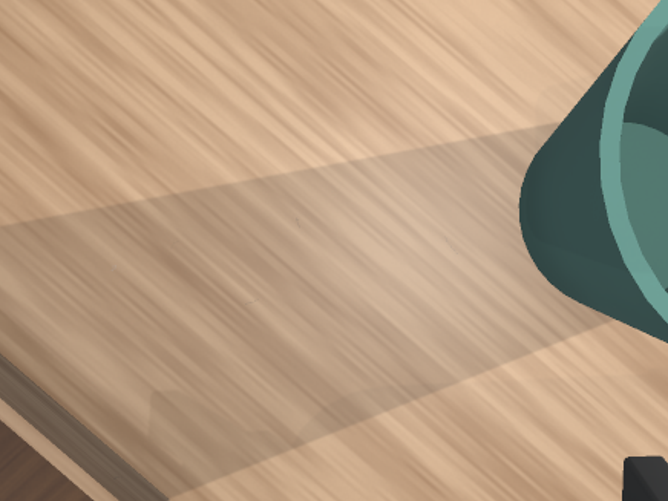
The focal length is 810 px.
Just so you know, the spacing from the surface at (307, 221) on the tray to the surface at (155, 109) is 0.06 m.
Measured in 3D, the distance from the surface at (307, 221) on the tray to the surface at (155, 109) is 0.06 m.
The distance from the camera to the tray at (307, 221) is 0.26 m.
